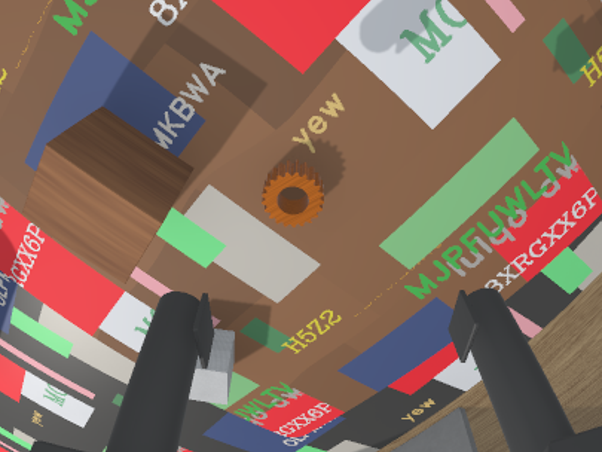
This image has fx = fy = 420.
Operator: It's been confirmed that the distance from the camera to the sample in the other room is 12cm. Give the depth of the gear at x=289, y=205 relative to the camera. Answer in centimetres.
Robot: 18.2
